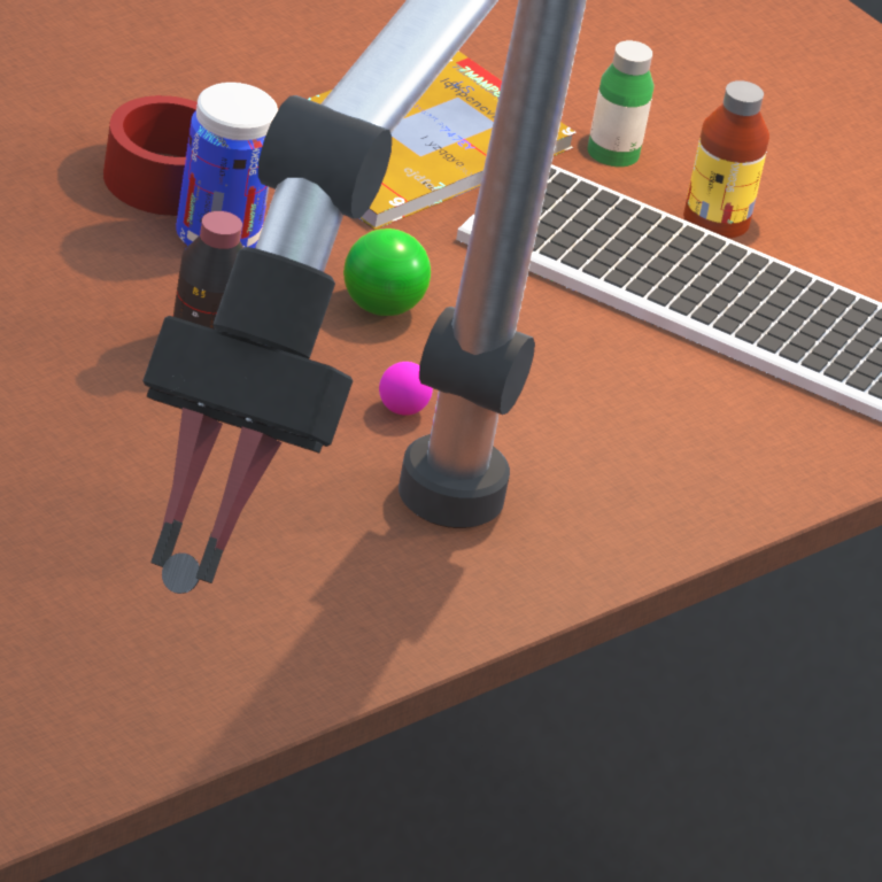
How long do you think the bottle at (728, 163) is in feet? 0.4 feet
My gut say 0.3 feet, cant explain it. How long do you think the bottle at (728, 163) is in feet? 0.4 feet
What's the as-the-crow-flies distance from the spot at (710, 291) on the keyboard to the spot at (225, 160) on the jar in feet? 1.3 feet
